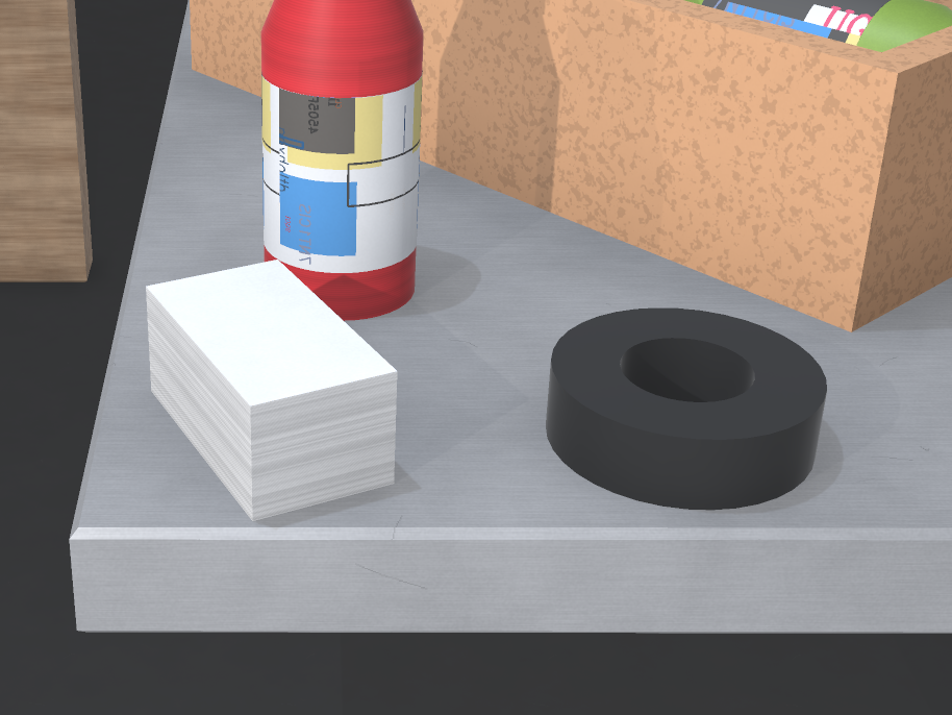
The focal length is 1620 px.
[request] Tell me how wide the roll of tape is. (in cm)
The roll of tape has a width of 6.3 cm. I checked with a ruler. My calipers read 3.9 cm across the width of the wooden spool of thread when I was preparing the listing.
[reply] 6.3 cm
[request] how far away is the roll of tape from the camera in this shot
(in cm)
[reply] roughly 36.7 cm
